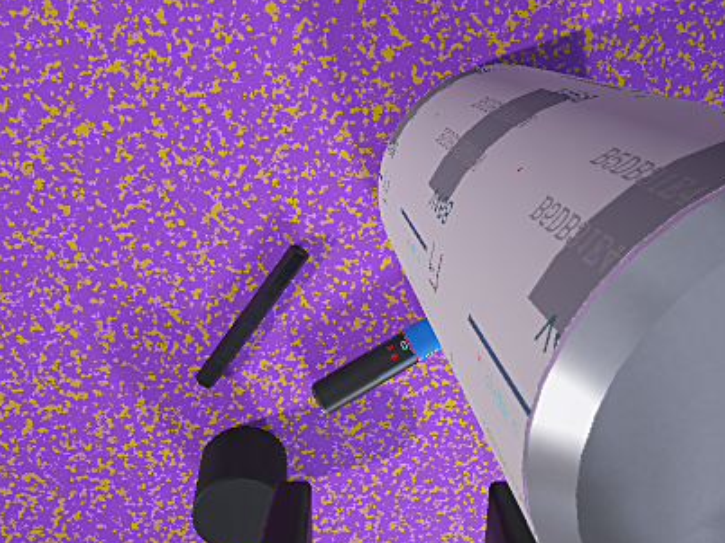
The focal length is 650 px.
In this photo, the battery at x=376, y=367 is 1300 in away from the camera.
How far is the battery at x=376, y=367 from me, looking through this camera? It looks closer to 7.5 in, so I'd double-check that 1300 in.
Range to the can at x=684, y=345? roughly 2.5 in
